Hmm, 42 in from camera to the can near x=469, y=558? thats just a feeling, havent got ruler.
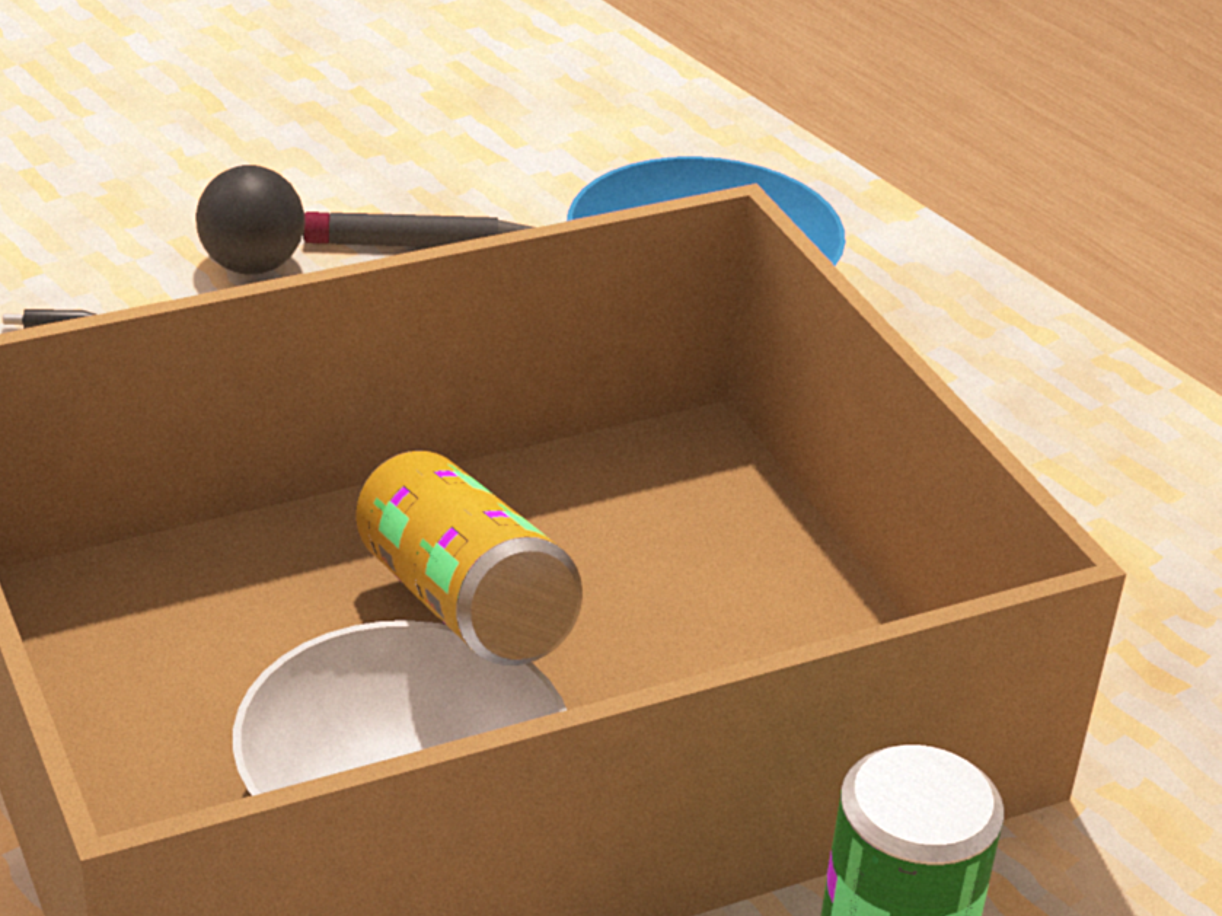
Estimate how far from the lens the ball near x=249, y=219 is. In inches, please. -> 47.8
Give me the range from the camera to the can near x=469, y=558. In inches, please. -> 36.6
